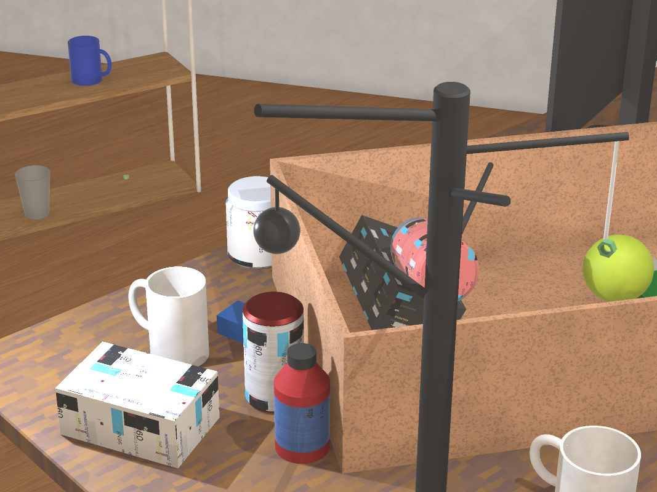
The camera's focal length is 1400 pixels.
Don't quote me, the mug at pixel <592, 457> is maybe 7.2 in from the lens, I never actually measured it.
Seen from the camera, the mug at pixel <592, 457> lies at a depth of 55.6 in.
